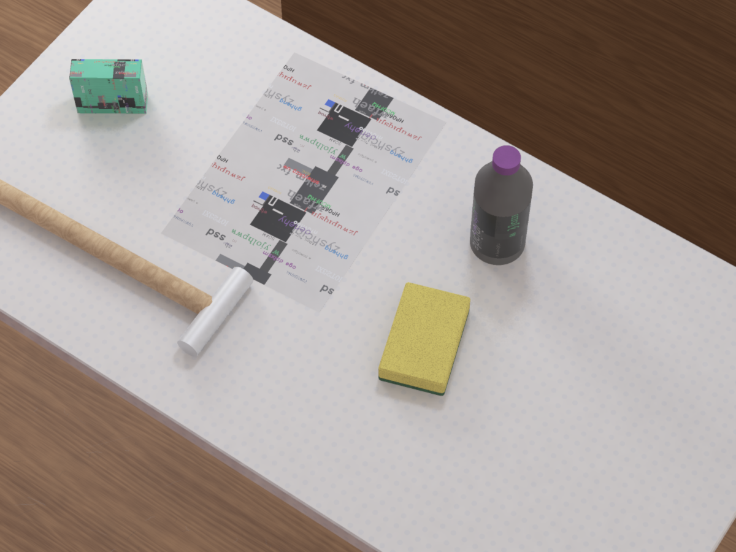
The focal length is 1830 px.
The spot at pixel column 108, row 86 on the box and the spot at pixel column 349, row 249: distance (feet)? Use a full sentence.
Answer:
Going straight from the spot at pixel column 108, row 86 on the box to the spot at pixel column 349, row 249 covers 1.1 feet.
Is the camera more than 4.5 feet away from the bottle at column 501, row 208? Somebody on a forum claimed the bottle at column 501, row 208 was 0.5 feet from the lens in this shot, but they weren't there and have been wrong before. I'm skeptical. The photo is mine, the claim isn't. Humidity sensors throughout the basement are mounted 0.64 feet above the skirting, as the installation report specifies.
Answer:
yes
